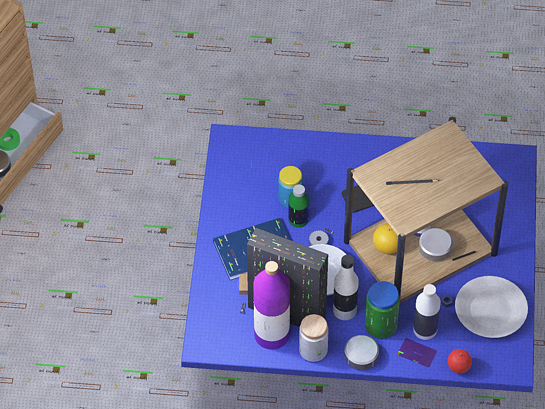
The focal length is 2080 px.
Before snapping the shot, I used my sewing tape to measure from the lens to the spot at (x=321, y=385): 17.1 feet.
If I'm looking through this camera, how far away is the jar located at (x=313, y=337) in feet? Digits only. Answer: 14.9
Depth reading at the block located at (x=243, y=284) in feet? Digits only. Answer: 15.5
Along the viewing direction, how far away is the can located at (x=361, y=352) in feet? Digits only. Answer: 15.1
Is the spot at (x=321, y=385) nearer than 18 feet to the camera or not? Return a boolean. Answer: True
